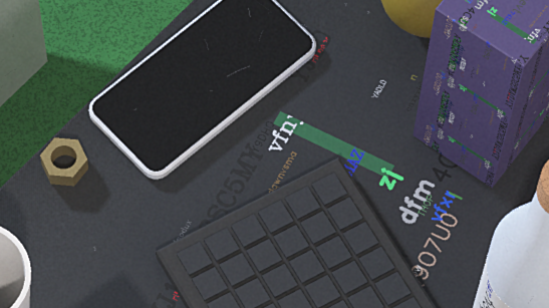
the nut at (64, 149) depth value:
1.42 meters
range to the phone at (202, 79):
1.44 meters
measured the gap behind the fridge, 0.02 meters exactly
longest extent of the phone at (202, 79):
0.14 meters
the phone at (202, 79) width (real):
0.07 meters
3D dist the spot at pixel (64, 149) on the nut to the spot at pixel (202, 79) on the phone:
0.1 meters
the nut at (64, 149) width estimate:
0.03 meters
